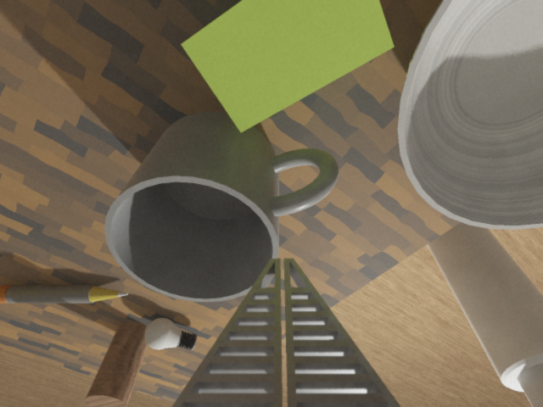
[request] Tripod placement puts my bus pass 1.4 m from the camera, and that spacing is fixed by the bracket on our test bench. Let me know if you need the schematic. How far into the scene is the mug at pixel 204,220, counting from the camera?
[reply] The camera is 0.23 m from the mug at pixel 204,220.
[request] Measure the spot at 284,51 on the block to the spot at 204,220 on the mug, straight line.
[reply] It comes to 0.14 m.
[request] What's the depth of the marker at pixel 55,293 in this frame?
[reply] About 0.28 m from the camera.
